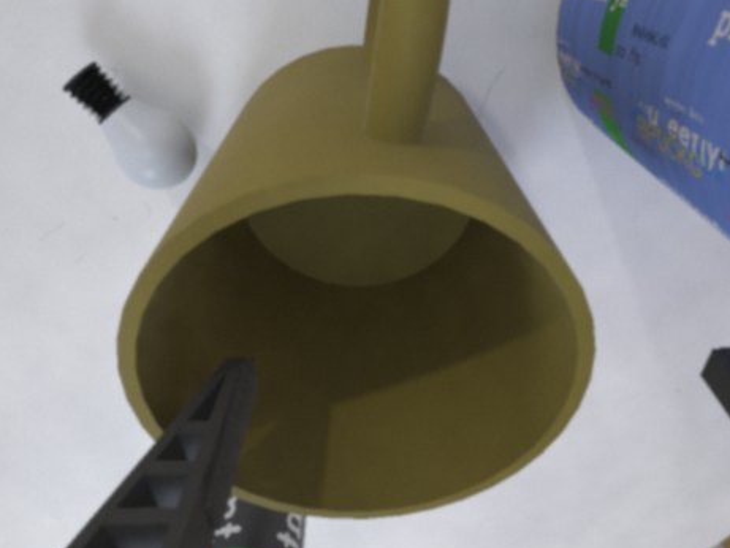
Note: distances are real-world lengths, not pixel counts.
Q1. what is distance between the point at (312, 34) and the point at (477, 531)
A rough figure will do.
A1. 0.27 metres

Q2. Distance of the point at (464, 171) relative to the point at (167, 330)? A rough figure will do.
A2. 0.07 metres

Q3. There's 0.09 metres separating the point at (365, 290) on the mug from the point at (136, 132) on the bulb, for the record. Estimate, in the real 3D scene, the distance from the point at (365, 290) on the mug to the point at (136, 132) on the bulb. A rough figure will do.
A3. 0.09 metres

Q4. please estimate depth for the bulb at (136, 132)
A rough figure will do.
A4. 0.14 metres

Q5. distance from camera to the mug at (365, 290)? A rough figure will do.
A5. 0.19 metres

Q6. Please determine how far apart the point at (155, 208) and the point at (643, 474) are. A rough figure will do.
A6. 0.27 metres

